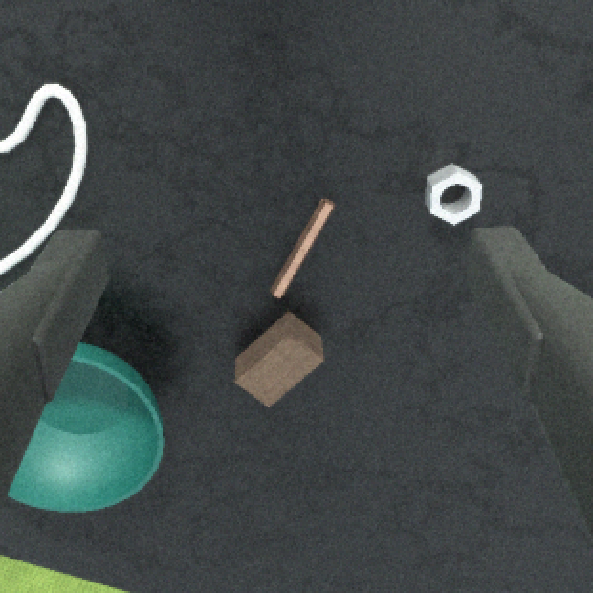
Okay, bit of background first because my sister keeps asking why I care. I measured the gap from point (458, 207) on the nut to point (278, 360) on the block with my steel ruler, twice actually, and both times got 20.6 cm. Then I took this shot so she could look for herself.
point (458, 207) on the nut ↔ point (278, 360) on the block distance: 20.6 cm
